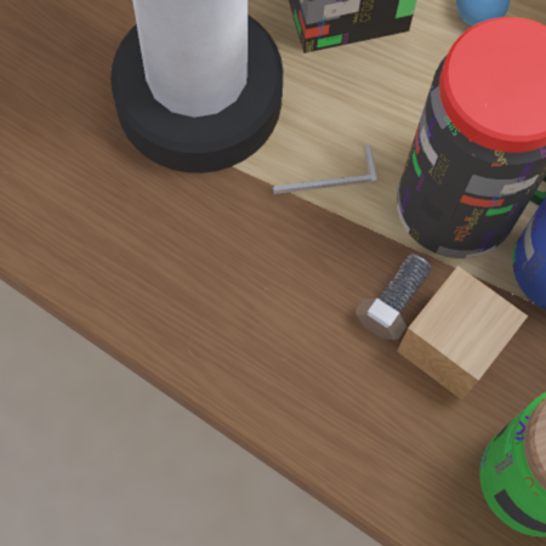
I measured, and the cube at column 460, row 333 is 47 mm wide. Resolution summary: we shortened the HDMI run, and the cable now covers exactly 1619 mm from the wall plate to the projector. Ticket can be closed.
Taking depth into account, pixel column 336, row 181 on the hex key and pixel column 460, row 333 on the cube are 135 mm apart.
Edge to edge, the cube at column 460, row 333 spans 47 mm.
